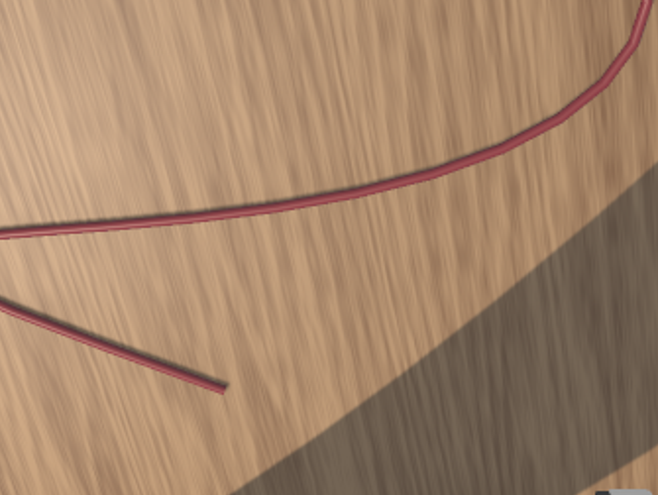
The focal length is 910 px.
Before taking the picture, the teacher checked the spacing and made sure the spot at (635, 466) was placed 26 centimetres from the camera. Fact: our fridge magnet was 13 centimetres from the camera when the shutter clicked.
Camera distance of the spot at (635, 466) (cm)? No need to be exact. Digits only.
26
